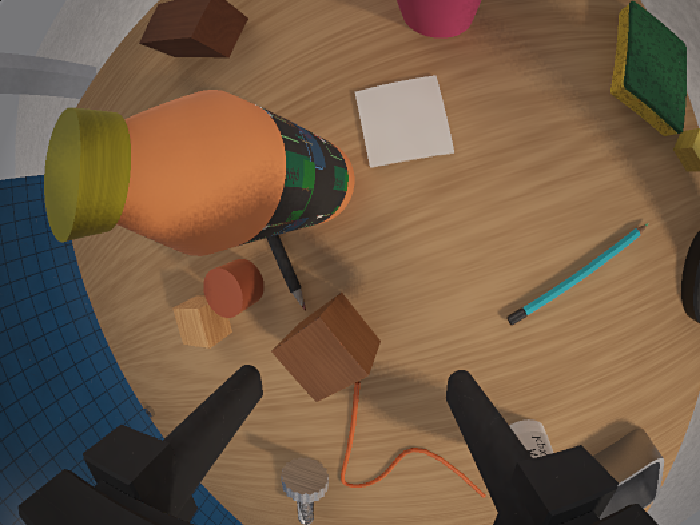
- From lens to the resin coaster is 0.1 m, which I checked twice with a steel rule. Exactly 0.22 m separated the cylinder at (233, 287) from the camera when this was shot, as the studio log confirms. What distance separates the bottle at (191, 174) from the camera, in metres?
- The depth is 0.073 m.
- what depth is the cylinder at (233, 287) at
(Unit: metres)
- That's 0.22 m.
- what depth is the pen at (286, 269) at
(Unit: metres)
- That's 0.231 m.
